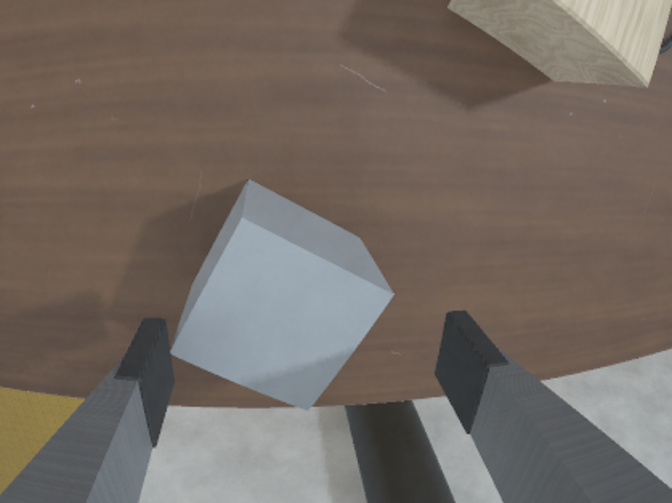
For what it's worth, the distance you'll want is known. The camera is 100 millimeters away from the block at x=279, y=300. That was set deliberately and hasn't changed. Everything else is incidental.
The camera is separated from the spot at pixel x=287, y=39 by 115 millimeters.
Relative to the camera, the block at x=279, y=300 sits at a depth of 100 millimeters.
